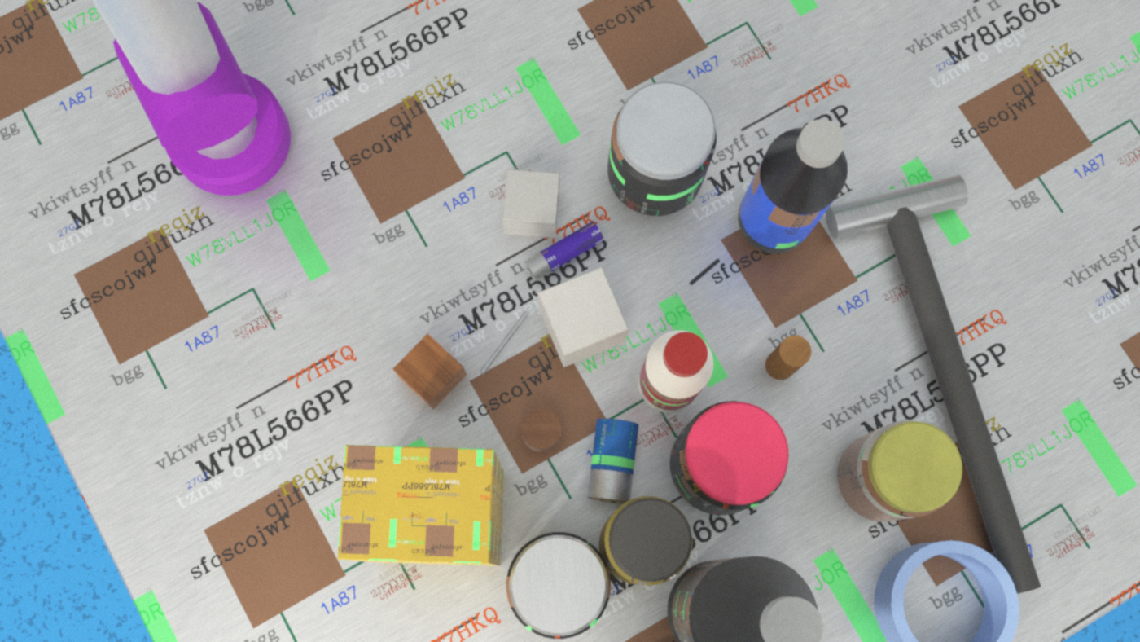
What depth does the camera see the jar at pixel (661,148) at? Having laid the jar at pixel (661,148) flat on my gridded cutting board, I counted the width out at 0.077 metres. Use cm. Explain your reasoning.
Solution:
Physical size ~ 7.7 cm (your figure)
Endpoints: (612, 130), (708, 167)
Size in pixels = sqrt((708 - 612)**2 + (167 - 130)**2) = 103 px
Focal length ~ 1200 px
Depth = focal length * physical size / size in pixels = 1200 * 7.7 / 103 = 89.7 cm
